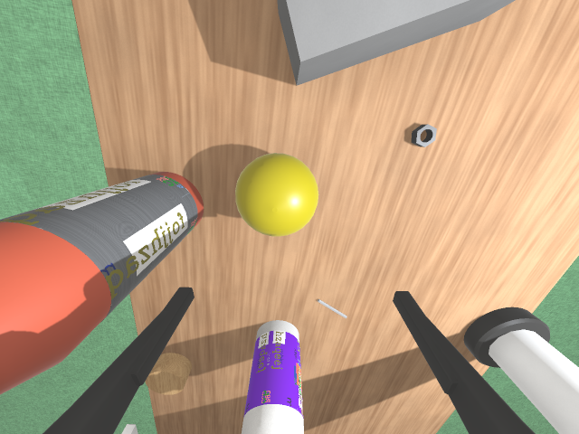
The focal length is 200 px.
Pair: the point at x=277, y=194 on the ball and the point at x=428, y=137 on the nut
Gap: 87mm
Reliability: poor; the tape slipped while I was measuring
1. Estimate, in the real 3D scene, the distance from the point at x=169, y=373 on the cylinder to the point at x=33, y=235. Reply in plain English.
278mm or so.
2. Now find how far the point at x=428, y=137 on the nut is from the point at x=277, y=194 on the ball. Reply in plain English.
That's roughly 147mm.
